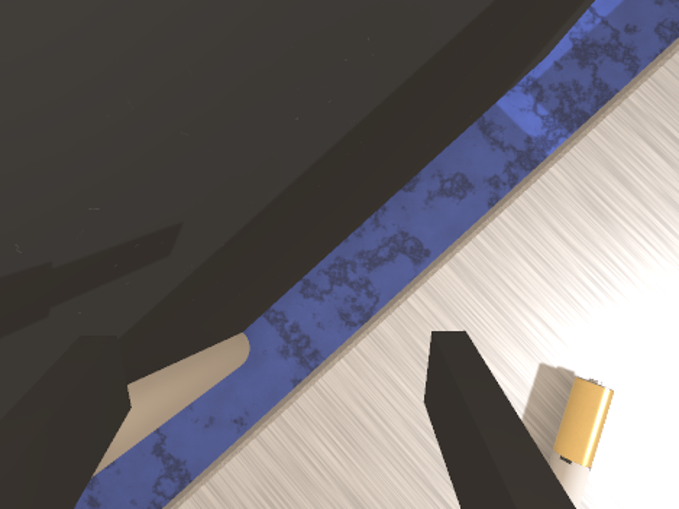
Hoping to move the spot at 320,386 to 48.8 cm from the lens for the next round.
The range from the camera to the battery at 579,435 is 16.9 cm.
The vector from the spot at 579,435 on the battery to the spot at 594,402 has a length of 1.4 cm.
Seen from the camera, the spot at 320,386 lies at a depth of 18.7 cm.
